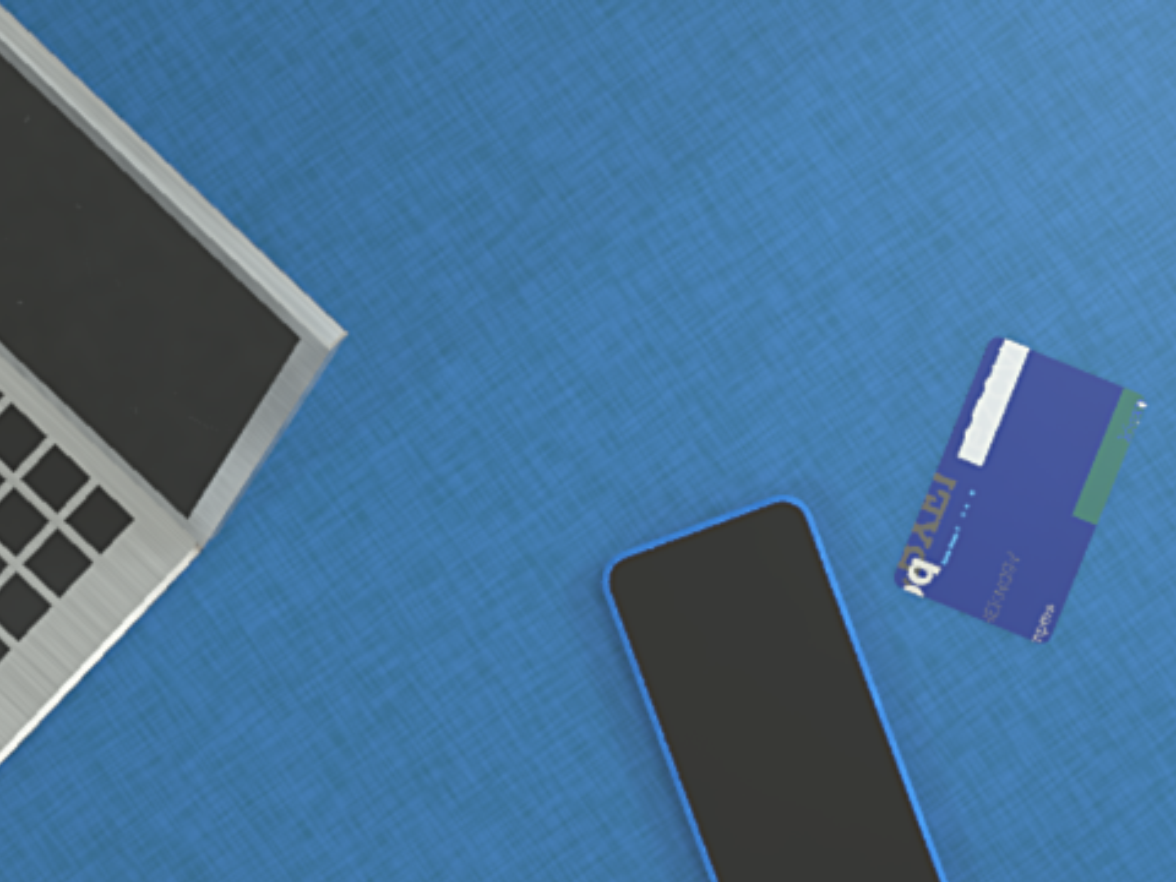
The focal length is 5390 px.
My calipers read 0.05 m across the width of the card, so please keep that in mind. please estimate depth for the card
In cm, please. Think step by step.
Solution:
Actual span ≈ 5.0 cm (from the question)
Opposite edges: (941, 458), (1095, 521)
Apparent span = √((1095 - 941)² + (521 - 458)²) = 166 px
Depth = focal length × actual span / apparent span = 5390 × 5.0 / 166 = 162.3 cm
